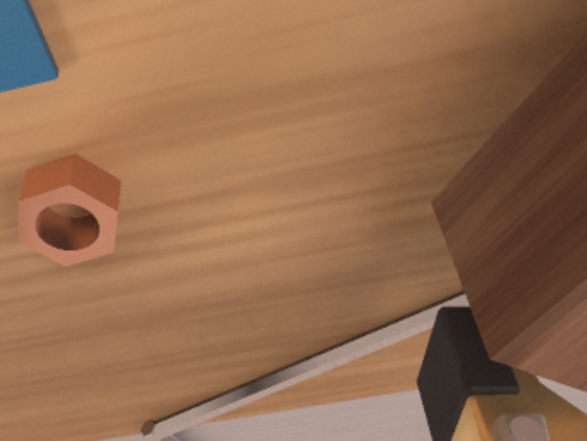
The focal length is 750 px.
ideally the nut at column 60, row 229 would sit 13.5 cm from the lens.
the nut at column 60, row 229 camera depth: 12.8 cm
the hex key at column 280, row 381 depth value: 16.3 cm
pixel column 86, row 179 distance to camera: 11.9 cm
